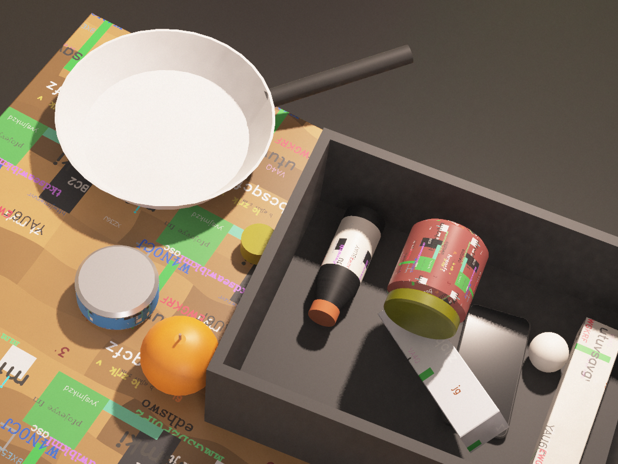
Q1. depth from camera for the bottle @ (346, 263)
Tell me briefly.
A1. Around 133 centimetres.

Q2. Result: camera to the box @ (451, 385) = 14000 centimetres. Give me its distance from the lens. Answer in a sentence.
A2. It looks closer to 124 centimetres, so I'd double-check that 14000 centimetres.

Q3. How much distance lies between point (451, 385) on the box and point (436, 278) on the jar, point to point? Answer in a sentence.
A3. It comes to 11 centimetres.

